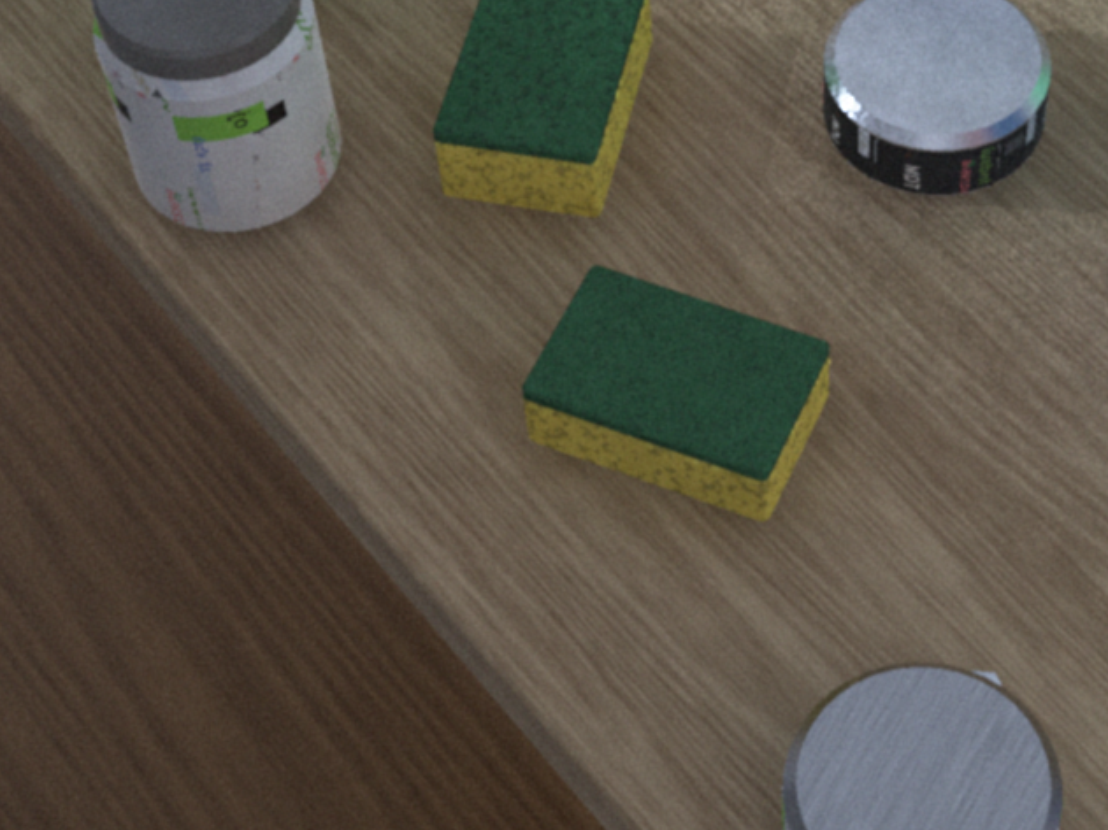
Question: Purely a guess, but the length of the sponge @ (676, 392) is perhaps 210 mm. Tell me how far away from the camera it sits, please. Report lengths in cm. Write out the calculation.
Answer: Real size ≈ 9.4 cm
Endpoints: (546, 344), (808, 436)
Size in pixels = √((808 − 546)² + (436 − 344)²) = 278 px
Focal length ≈ 2590 px
Distance = focal length × real size ÷ size in pixels = 2590 × 9.4 ÷ 278 = 87.6 cm
